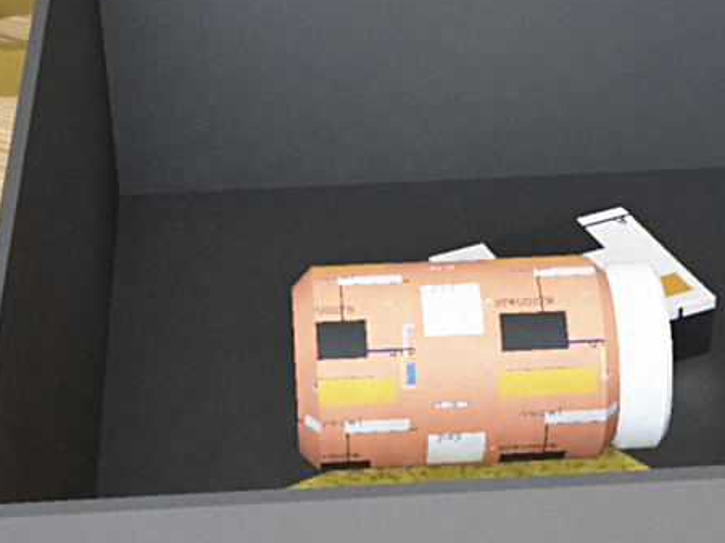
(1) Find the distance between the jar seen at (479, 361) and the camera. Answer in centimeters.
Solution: roughly 57.1 cm
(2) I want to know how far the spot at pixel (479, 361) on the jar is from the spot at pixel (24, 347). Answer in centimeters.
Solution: roughly 13.5 cm
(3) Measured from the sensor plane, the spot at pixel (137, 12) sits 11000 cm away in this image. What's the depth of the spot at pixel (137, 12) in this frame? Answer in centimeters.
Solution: About 78 cm, going by the photo. Is 11000 cm a typo?
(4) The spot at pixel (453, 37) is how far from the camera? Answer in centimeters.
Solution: roughly 79.4 cm
